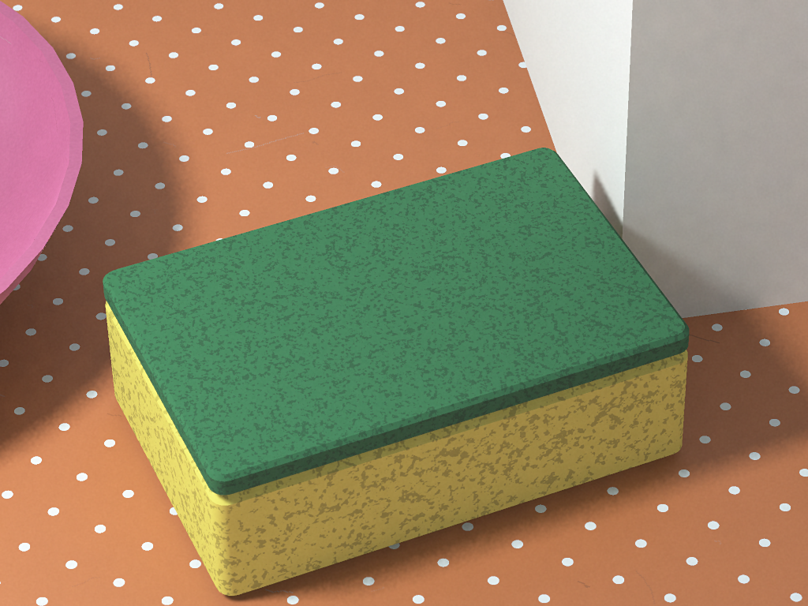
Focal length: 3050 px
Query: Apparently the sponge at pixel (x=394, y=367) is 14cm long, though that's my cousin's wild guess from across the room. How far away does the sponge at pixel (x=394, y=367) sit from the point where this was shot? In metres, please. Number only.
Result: 0.651
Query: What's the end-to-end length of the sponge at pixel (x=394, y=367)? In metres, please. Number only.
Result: 0.119
